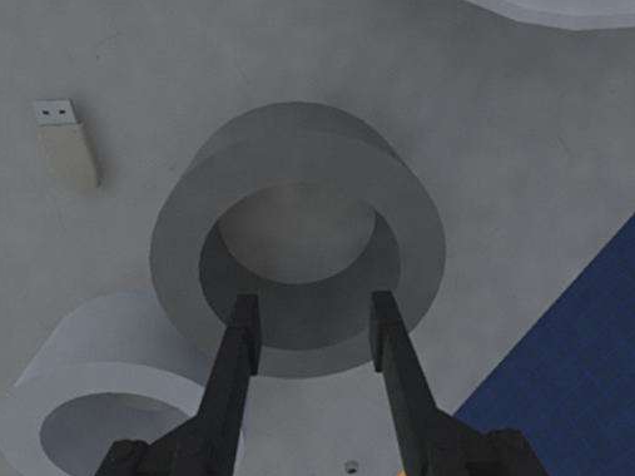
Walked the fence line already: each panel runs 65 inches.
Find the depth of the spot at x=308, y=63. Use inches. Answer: 6.2
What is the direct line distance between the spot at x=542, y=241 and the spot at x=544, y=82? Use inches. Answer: 3.2
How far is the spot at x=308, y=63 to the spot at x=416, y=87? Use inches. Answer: 1.8
